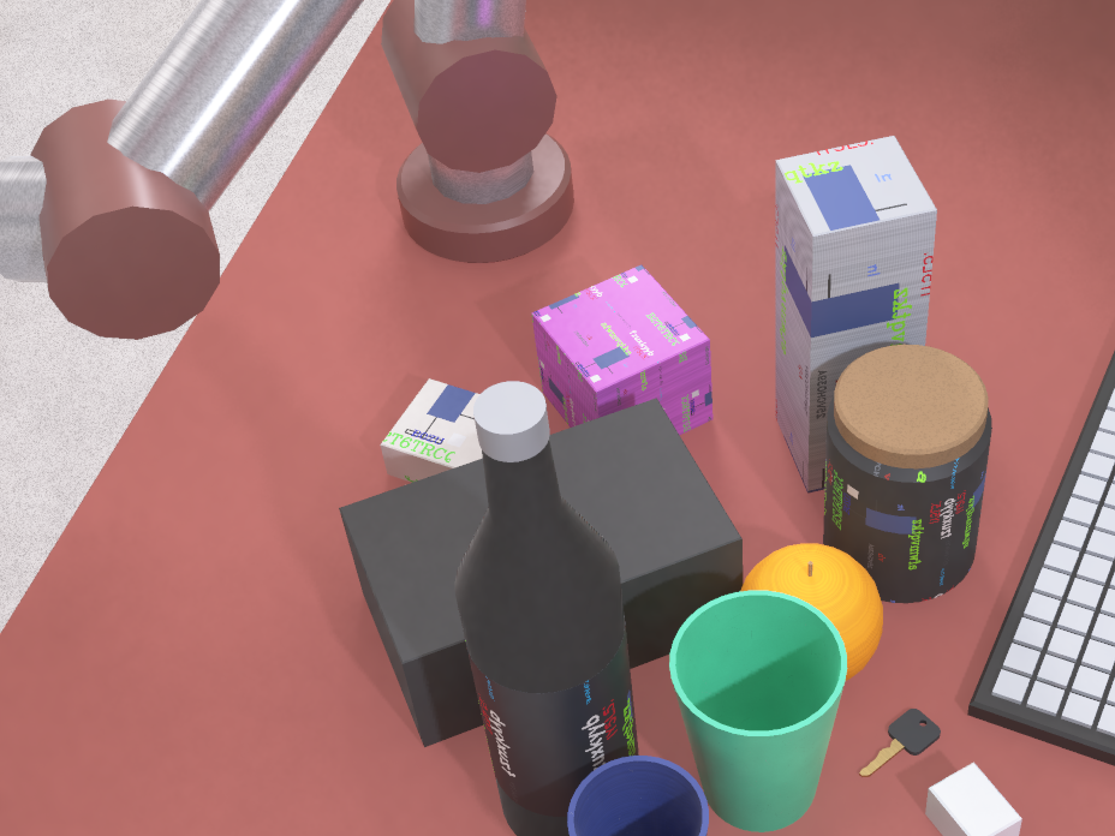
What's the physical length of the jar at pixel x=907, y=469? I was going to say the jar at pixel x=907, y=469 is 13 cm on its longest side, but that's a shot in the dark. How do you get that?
Distance ≈ 98.5 cm
Endpoints: (903, 602), (912, 345)
Size in pixels = √((912 - 903)² + (602 - 345)²) = 257 px
Focal length ≈ 1770 px
Actual size = distance × size in pixels / focal length = 98.5 × 257 / 1770 = 14.3 cm
